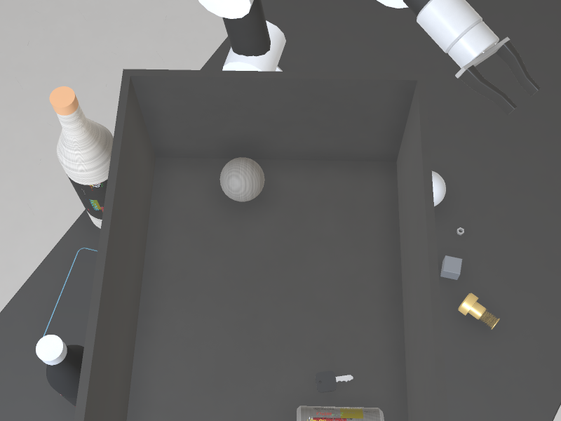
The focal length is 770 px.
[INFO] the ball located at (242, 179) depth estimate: 112.4 cm
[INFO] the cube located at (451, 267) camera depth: 110.4 cm
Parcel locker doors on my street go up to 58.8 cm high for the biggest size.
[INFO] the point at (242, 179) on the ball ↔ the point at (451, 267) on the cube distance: 32.7 cm
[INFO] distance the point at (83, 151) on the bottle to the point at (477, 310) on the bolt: 57.6 cm
